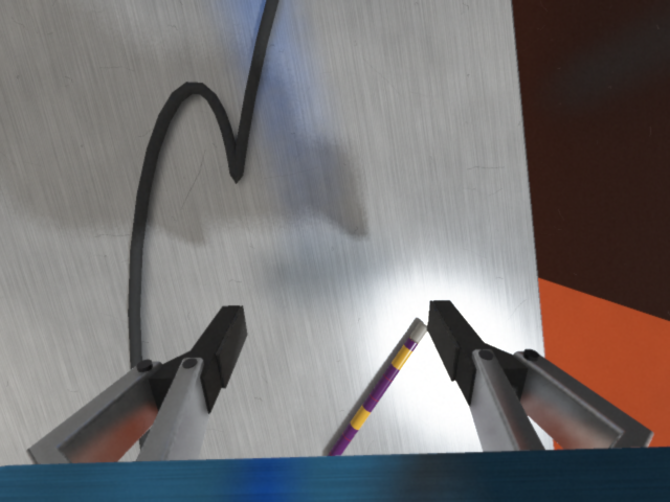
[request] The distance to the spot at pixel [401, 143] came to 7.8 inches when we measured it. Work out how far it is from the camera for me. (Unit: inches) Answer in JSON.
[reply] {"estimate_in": 7.8}
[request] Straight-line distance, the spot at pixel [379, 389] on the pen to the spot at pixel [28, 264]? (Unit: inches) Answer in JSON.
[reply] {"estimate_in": 9.5}
